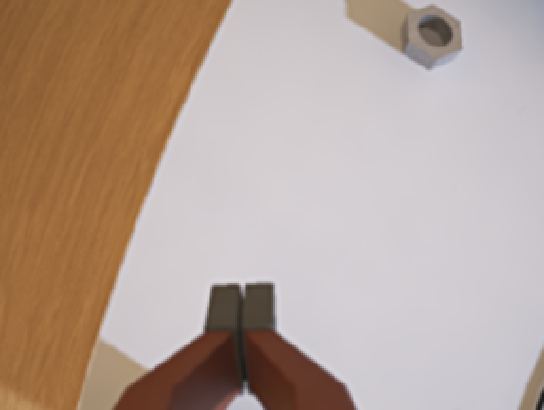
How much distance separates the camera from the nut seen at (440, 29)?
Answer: It's roughly 19.7 cm from the lens.
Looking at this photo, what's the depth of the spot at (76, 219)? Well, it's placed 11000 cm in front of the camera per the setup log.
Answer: About 98.1 cm, going by the photo. Is 11000 cm a typo?
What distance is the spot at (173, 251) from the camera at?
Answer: About 19.3 cm from the camera.
